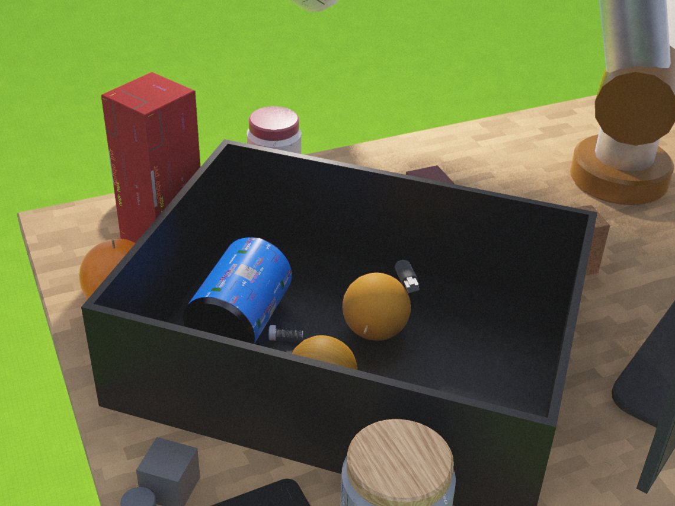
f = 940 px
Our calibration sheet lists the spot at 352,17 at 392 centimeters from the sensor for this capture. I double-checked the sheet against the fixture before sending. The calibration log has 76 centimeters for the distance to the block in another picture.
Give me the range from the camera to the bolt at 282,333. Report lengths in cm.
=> 100.7 centimeters.
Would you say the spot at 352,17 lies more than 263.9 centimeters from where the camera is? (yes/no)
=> Yes.
